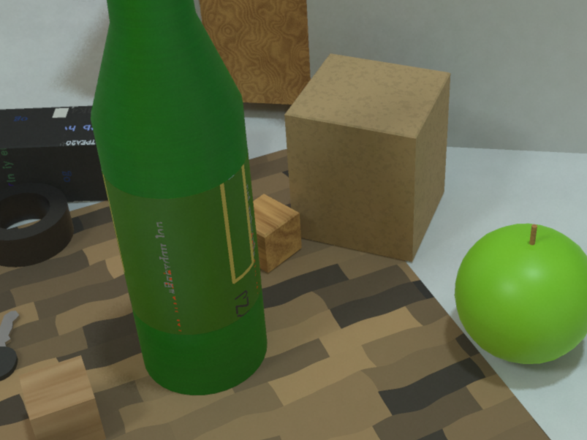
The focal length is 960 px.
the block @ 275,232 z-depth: 49.9cm.
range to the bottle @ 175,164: 36.6cm.
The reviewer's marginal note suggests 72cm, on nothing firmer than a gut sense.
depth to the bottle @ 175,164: 36.6cm.
